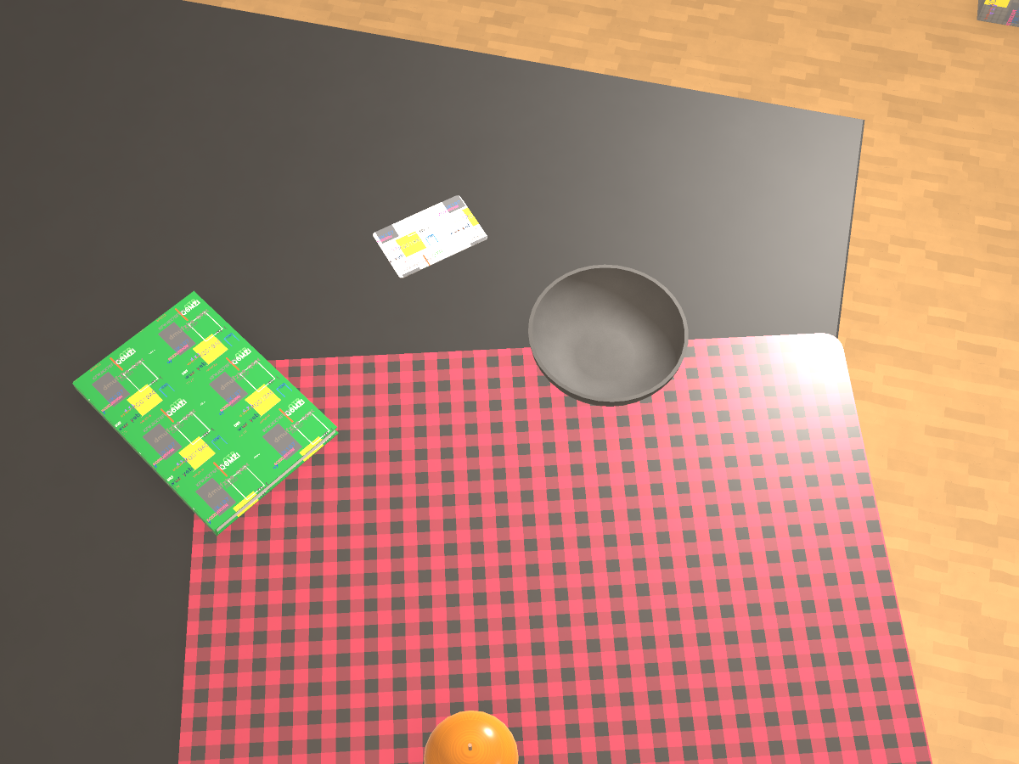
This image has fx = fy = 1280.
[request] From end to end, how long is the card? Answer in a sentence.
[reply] The span of the card along its longest direction is 3.3 inches.
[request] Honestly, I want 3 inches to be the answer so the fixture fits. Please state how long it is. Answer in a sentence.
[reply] The overall length of the card works out to 3.3 inches.
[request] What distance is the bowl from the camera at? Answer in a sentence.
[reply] Measured from the camera, the bowl is 41.7 inches away.
